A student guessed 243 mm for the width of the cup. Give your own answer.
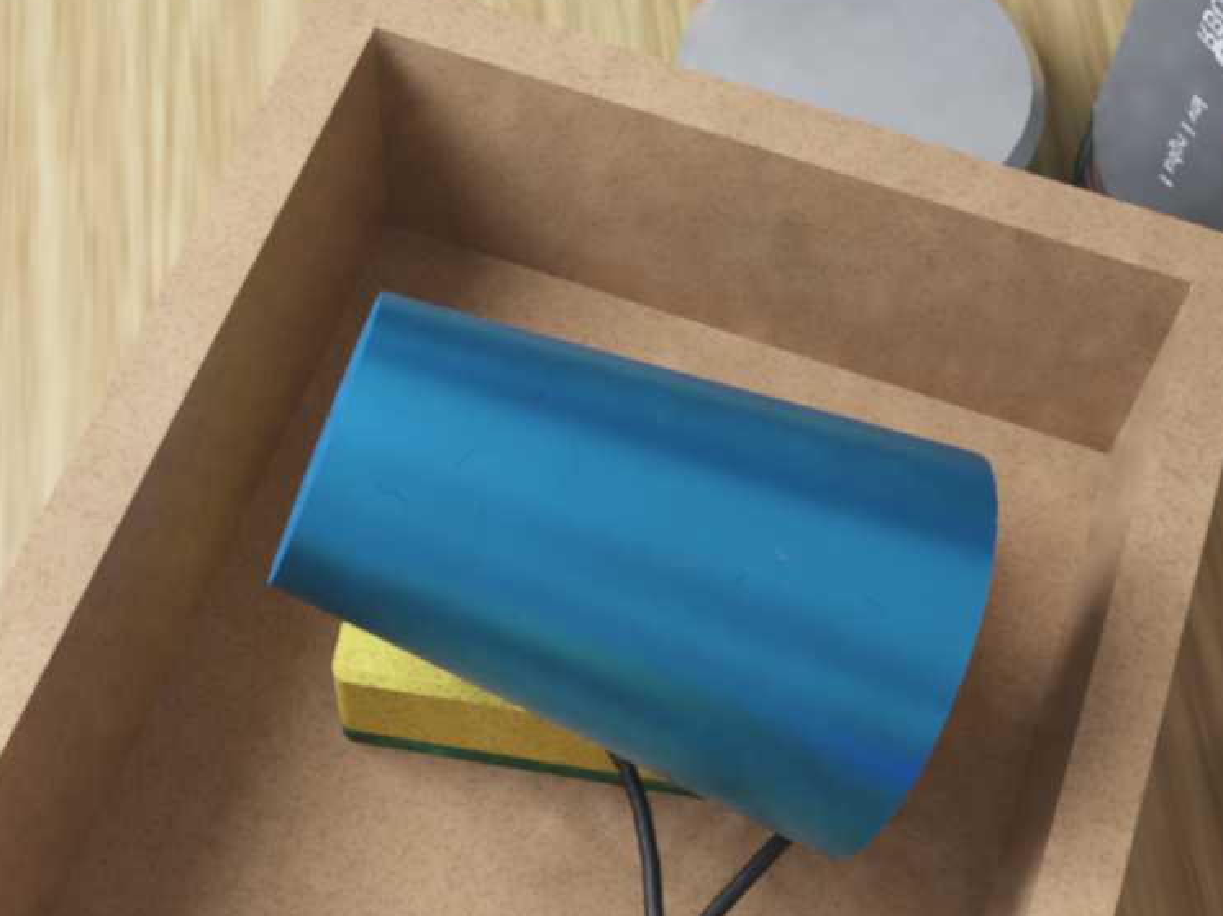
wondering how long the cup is 110 mm
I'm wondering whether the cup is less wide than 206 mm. yep
